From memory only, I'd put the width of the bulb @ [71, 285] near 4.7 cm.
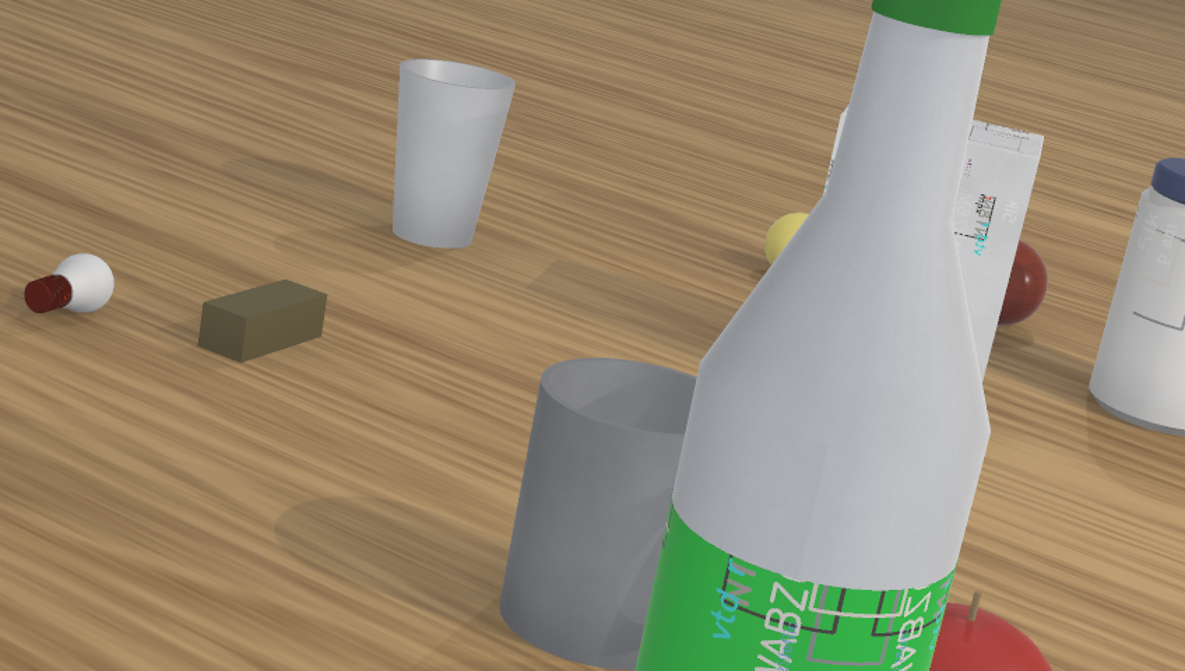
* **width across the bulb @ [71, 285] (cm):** 2.6
